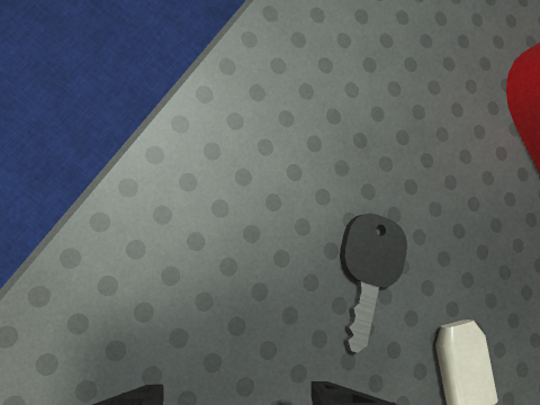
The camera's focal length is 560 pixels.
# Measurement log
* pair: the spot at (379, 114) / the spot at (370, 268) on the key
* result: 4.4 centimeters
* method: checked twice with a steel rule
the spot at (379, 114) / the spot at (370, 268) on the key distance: 4.4 centimeters
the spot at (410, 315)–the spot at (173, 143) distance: 7.9 centimeters
